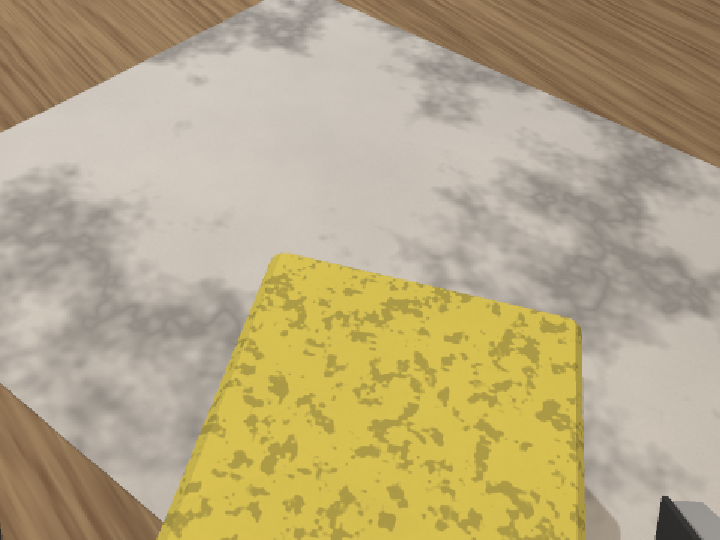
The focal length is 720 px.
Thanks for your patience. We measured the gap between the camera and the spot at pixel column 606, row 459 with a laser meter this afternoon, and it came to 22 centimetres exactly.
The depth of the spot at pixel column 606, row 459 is 22 centimetres.
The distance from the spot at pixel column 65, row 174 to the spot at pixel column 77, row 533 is 15 centimetres.
